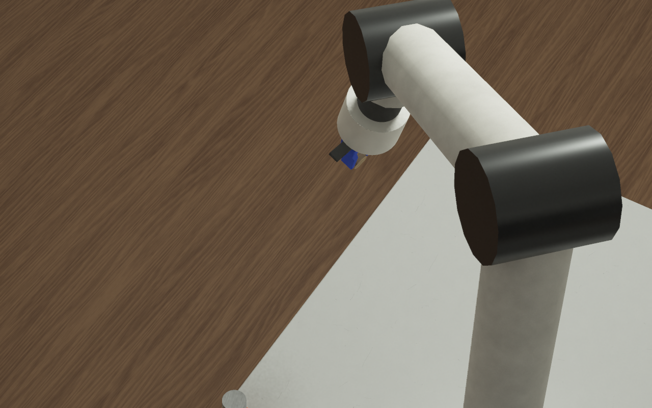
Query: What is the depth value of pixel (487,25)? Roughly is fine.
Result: 143 inches.
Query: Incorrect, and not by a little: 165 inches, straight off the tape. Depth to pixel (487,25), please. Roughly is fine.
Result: 165 inches.
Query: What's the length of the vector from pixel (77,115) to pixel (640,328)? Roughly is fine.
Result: 77 inches.
